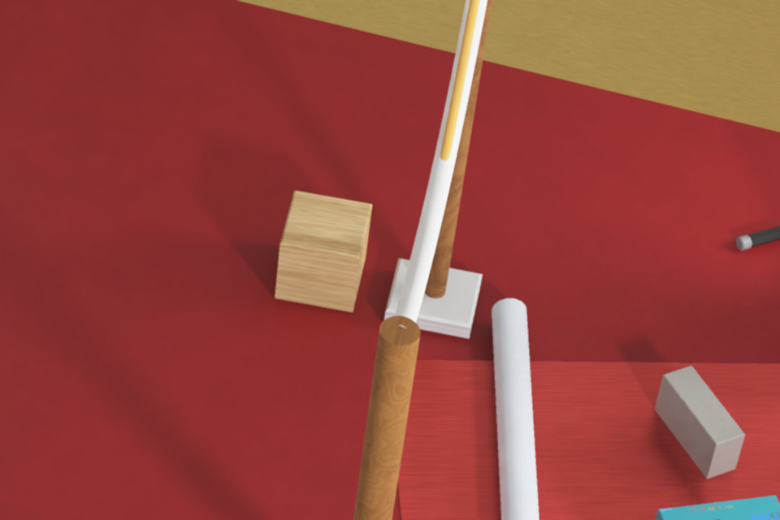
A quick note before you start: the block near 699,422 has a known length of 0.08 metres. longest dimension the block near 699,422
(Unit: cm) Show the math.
True size = 8.0 cm (as stated)
There's nothing to calculate: the length is 8.0 cm.
